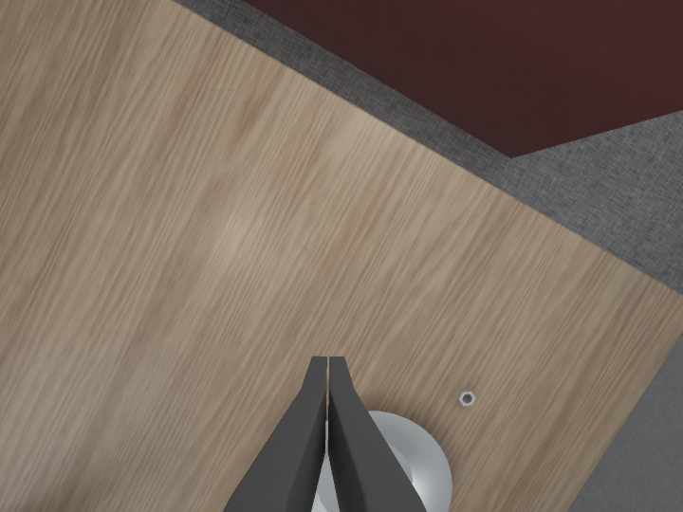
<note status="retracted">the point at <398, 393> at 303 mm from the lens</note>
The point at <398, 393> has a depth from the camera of 395 mm.
